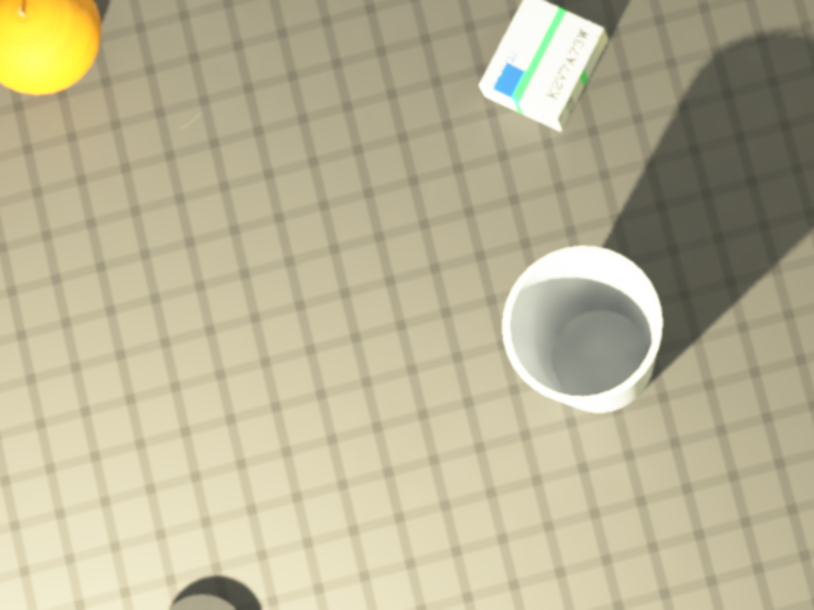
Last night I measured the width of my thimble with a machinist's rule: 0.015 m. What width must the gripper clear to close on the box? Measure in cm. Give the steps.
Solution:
Distance ~ 229.6 cm
Endpoints: (503, 41), (585, 82)
Size in pixels = sqrt((585 - 503)**2 + (82 - 41)**2) = 92 px
Focal length ~ 4000 px
Real size = distance * size in pixels / focal length = 229.6 * 92 / 4000 = 5.3 cm
